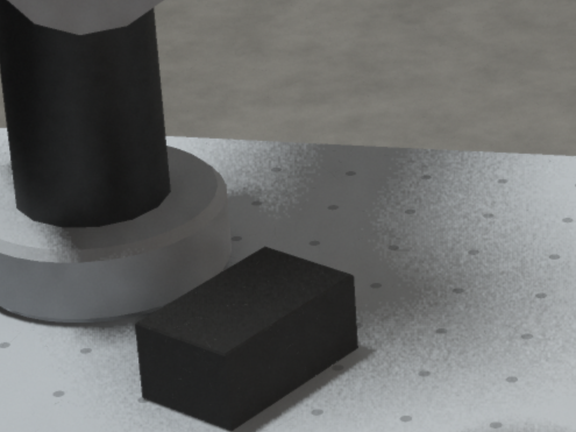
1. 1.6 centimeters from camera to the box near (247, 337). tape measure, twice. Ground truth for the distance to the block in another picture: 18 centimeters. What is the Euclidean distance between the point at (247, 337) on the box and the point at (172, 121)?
about 211.7 centimeters
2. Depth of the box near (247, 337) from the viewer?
Roughly 108.4 centimeters. The 1.6 centimeters figure must have the wrong number or unit.
